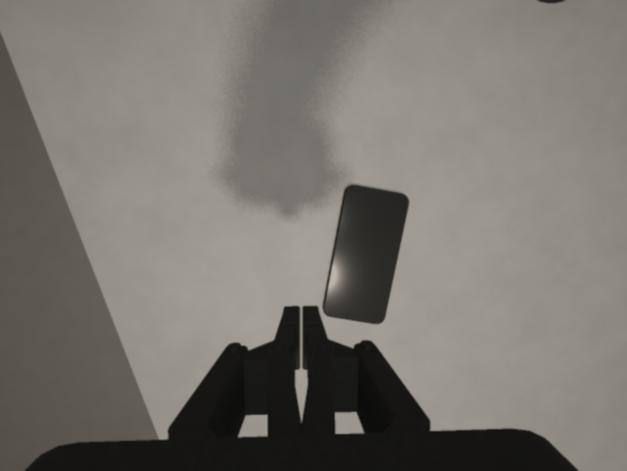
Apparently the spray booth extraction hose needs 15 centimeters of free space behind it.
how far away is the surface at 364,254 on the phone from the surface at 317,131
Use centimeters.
about 14.1 centimeters
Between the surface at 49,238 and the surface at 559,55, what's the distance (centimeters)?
about 155.6 centimeters
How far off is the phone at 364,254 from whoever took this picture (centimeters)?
about 33 centimeters
